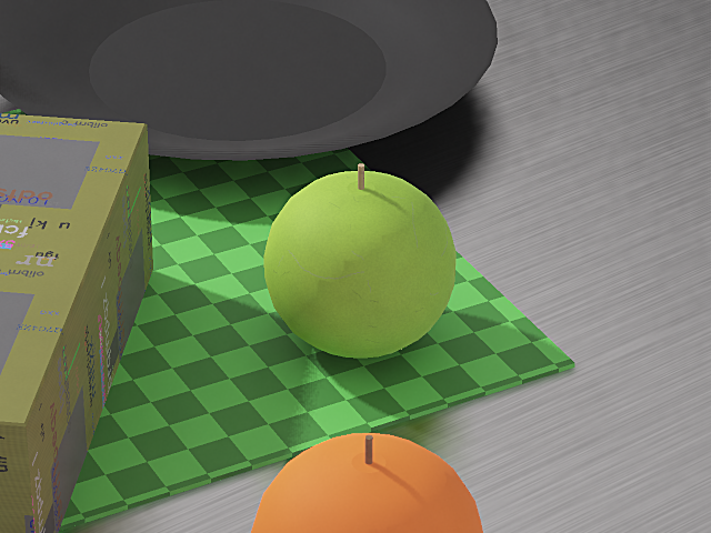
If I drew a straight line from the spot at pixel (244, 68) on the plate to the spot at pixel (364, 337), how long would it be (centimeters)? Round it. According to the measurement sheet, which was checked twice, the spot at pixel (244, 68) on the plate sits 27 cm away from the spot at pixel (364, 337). 27
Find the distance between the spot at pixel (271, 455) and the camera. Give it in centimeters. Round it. 96
